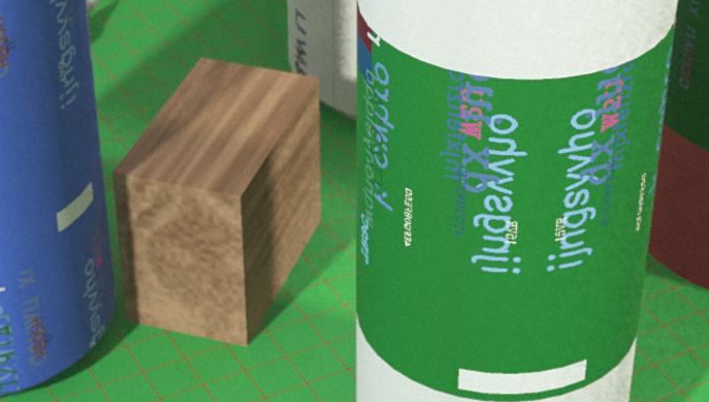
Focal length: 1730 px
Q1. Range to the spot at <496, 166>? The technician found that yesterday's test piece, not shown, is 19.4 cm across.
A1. 31.3 cm

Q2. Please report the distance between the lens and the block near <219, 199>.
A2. 39.8 cm

